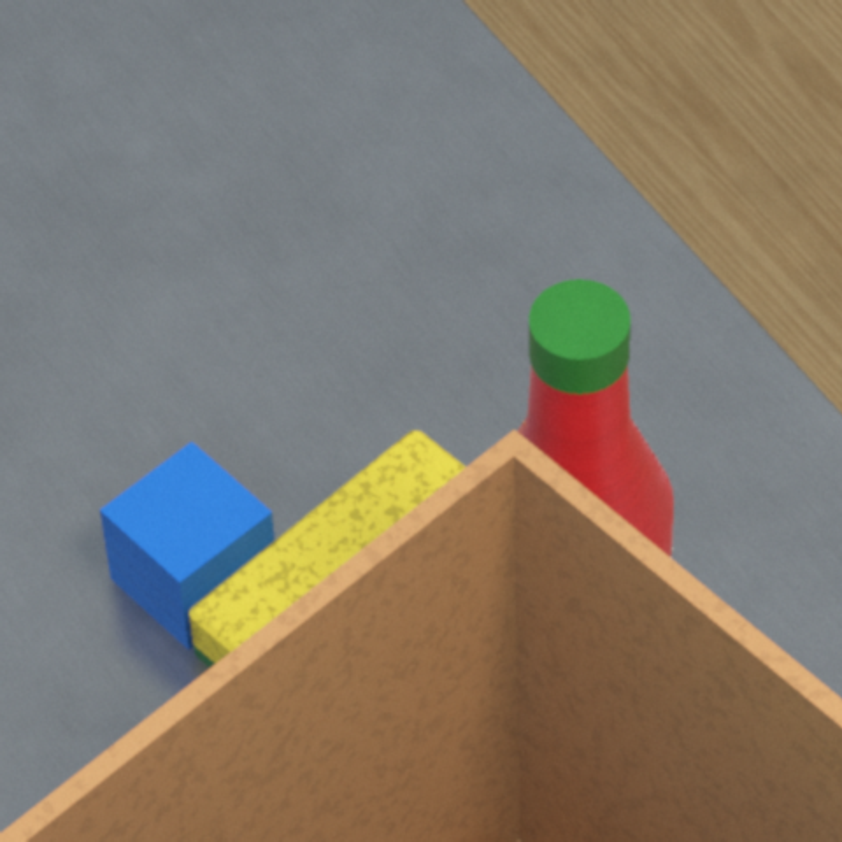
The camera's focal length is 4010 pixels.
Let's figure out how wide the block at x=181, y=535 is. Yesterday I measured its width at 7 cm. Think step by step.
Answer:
Actual span = 7.0 cm (from the question)
No estimate is needed, so the answer is 7.0 cm.
